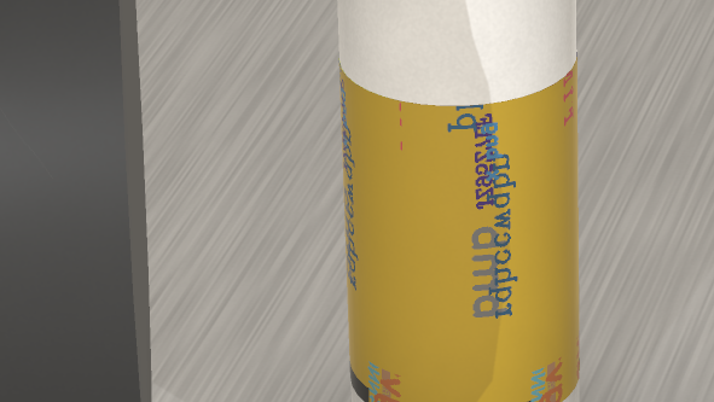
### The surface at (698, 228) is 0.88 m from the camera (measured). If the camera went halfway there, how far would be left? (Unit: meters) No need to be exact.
0.44 m

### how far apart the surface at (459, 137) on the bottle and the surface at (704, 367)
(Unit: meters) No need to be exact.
0.1 m

